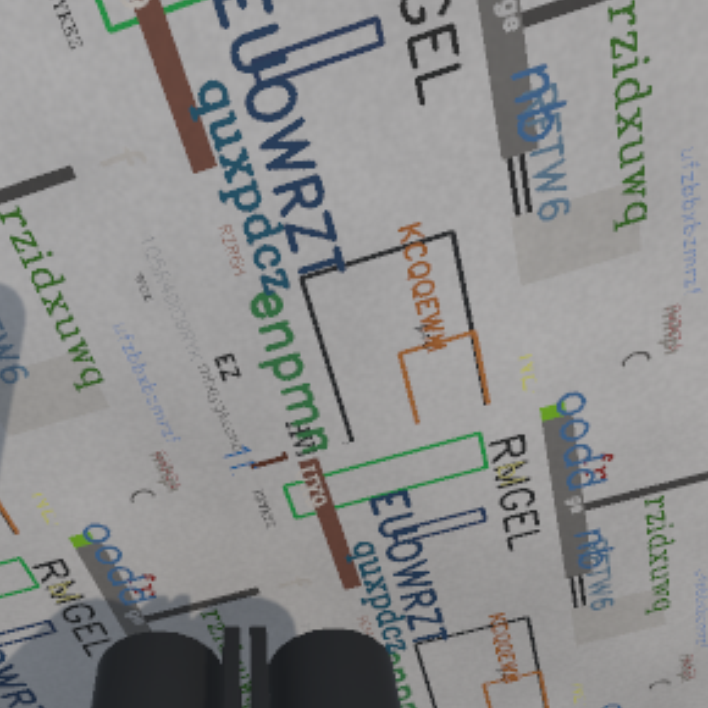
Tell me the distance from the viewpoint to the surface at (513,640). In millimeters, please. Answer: 119mm
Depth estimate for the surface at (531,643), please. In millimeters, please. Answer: 120mm
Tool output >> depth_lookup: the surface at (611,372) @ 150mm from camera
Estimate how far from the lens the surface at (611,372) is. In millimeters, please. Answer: 150mm
